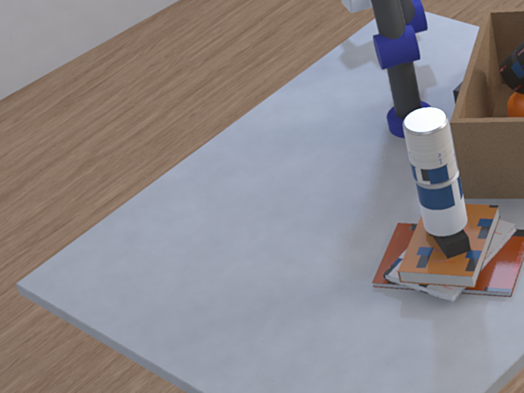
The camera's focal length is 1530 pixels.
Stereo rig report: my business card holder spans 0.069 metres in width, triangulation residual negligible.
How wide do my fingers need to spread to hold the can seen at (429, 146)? roughly 0.07 metres
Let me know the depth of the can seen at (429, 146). I'd say 2.48 metres.
